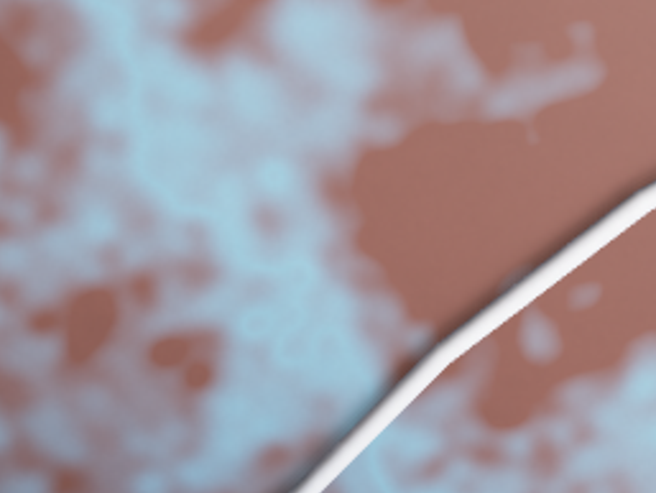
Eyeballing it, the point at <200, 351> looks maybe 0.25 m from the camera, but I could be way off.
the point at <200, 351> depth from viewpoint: 0.195 m
